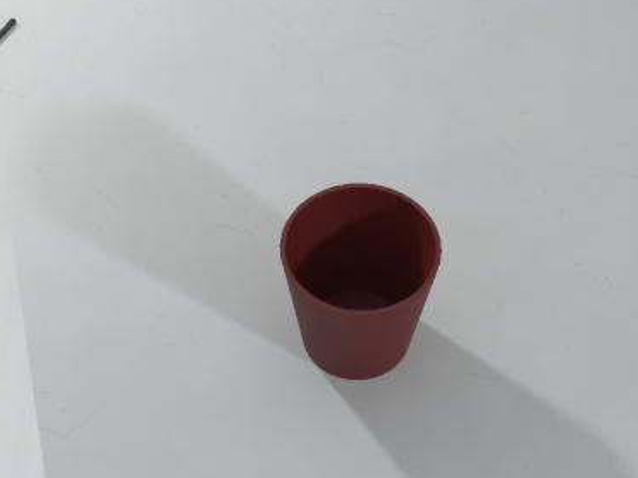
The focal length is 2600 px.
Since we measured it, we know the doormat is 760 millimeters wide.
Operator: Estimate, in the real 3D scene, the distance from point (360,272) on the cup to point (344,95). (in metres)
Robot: About 0.15 meters
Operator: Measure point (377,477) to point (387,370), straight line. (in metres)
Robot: About 0.07 meters
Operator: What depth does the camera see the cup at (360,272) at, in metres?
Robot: About 1.54 meters
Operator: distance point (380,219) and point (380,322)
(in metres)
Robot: About 0.08 meters
